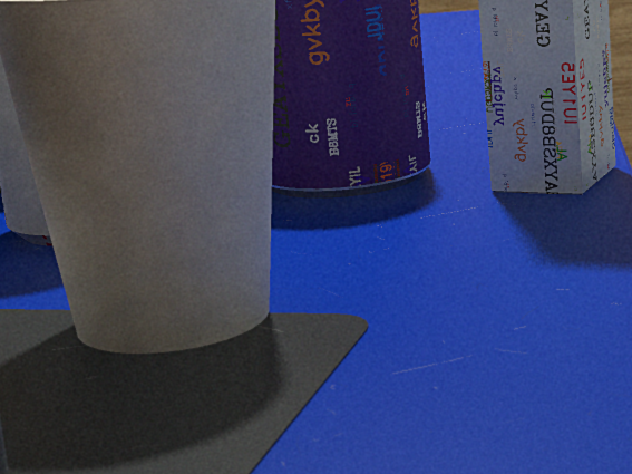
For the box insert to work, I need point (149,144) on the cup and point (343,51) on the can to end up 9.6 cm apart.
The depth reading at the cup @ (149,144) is 40.4 cm.
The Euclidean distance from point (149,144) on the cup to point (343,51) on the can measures 18.1 cm.
